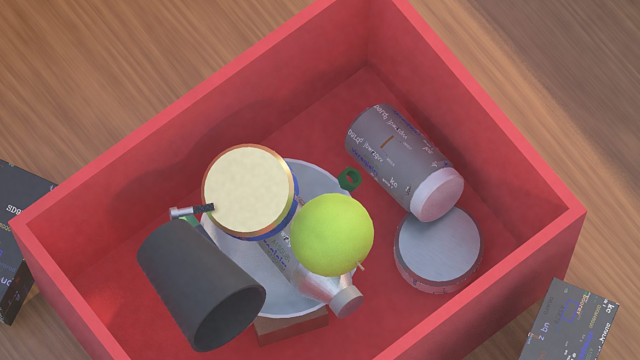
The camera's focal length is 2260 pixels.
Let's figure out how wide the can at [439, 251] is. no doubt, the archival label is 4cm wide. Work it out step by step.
Distance: about 213.5 cm
Opposite edges: (395, 258), (483, 243)
Size in the image = sqrt((483 - 395)^2 + (258 - 243)^2) = 89 px
Actual size = distance * size in the image / focal length = 213.5 * 89 / 2260 = 8.4 cm
